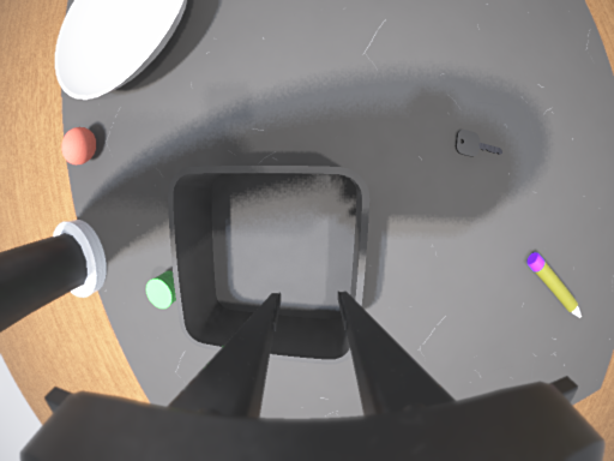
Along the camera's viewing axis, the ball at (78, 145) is 0.212 meters out.
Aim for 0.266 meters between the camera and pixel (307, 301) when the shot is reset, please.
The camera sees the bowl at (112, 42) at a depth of 0.217 meters.
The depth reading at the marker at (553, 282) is 0.201 meters.
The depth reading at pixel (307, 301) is 0.242 meters.
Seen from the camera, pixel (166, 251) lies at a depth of 0.254 meters.
